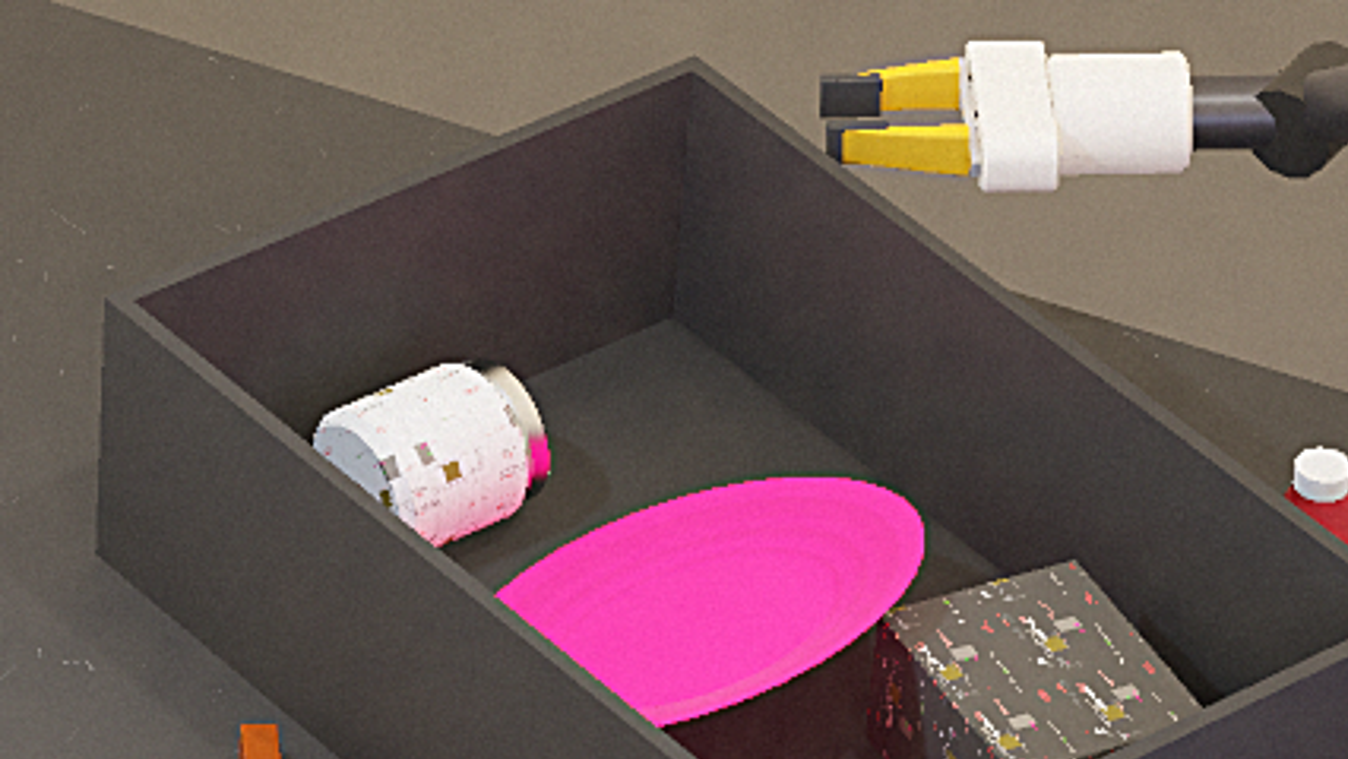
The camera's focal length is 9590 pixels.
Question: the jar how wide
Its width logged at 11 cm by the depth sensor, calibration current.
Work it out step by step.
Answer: Physical size = 11.0 cm (your figure)
So the width is 11.0 cm.
